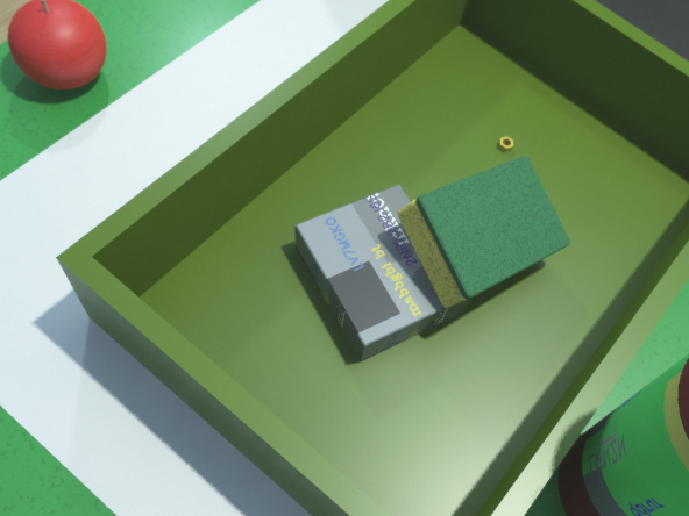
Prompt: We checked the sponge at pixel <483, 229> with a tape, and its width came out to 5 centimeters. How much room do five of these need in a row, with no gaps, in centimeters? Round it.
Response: Going by the figure you gave, it's 25 centimeters.

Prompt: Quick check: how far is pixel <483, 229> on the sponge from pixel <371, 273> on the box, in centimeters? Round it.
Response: Straight line: 6 centimeters.

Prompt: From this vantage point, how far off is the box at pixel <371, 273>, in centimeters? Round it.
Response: Depth: 35 centimeters.

